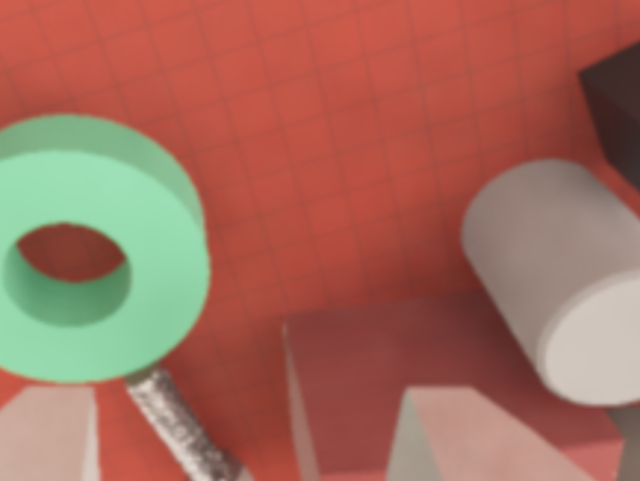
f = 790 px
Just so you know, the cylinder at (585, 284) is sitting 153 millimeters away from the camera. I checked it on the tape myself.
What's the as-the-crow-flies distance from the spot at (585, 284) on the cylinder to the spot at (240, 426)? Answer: 104 millimeters
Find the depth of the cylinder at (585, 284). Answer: 153 millimeters
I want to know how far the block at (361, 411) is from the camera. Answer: 172 millimeters
